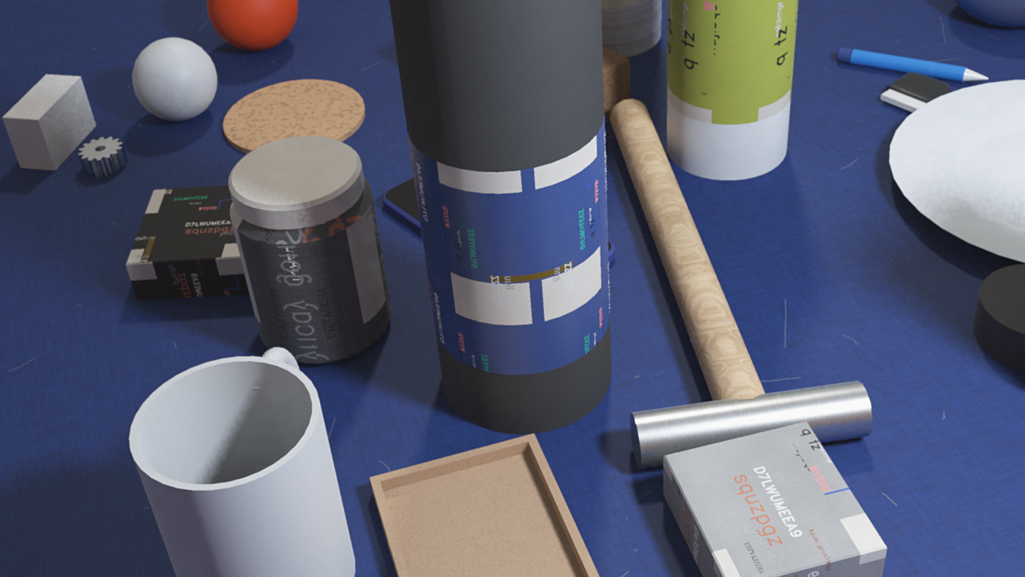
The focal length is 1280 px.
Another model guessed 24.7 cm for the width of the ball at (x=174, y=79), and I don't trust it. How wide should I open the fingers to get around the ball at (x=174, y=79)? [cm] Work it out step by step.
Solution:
Distance ~ 87.0 cm
Edge pixels: (132, 79), (217, 79)
Size in pixels = 217 - 132 = 85 px
Real size = distance * size in pixels / focal length = 87.0 * 85 / 1280 = 5.8 cm
